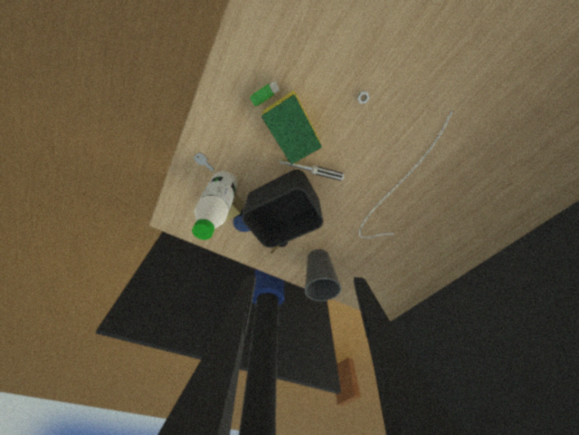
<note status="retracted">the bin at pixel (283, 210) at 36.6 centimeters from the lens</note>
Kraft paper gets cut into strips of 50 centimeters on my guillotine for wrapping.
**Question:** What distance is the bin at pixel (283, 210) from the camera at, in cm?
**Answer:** about 50.9 centimeters

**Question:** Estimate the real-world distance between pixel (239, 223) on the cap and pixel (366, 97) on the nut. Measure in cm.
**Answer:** about 32.9 centimeters

